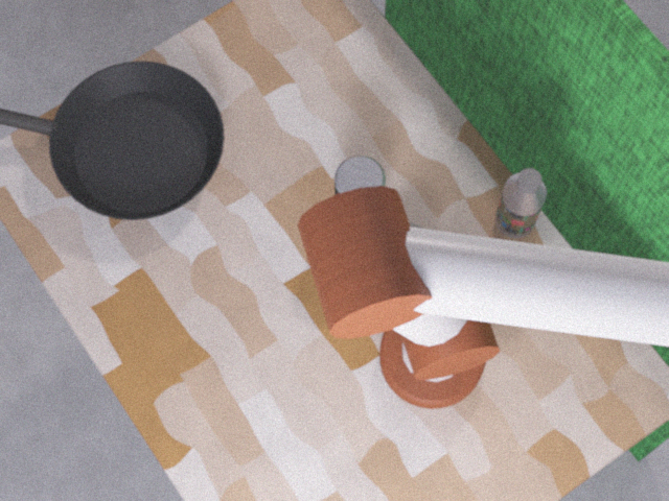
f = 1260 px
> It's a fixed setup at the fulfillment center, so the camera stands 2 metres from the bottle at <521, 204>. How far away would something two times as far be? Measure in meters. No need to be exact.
It works out to 4 metres.
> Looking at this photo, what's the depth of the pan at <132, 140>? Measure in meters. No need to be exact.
The depth is 2.2 metres.
